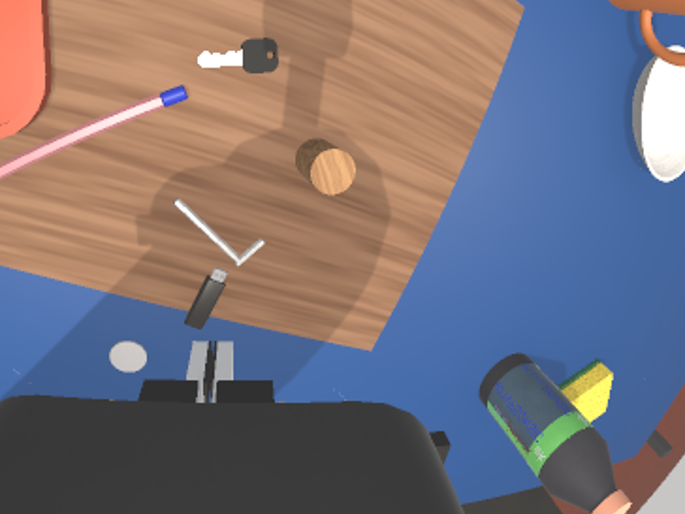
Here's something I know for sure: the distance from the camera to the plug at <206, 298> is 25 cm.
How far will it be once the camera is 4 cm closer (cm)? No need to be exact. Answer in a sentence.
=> Going by the figure you gave, it's 21 cm.
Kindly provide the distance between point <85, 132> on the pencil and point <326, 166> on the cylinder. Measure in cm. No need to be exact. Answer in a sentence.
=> A straight line from point <85, 132> on the pencil to point <326, 166> on the cylinder would be 12 cm long.
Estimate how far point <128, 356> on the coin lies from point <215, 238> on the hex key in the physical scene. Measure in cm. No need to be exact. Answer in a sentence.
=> Point <215, 238> on the hex key and point <128, 356> on the coin are 10 cm apart.
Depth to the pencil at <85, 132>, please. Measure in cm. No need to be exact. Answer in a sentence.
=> The camera sees the pencil at <85, 132> at a depth of 19 cm.
